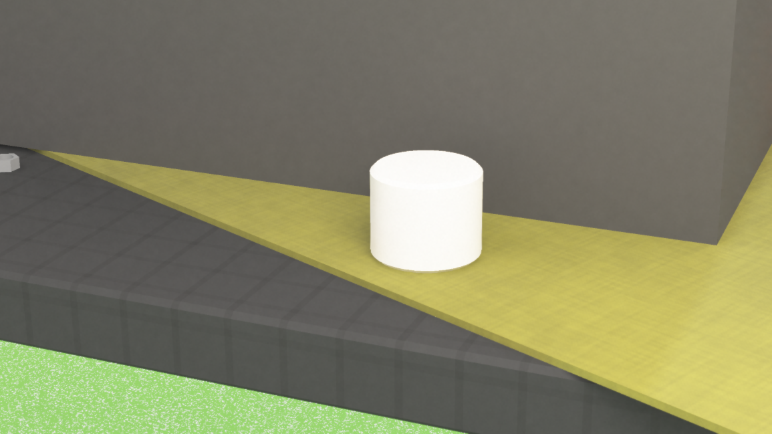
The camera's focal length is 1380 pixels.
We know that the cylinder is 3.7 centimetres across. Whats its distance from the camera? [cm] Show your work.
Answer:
Physical size ≈ 3.7 cm (from the question)
Endpoints: (370, 211), (481, 211)
Apparent size = 481 - 370 = 111 px
Depth = focal length · physical size / apparent size = 1380 · 3.7 / 111 = 46.0 cm
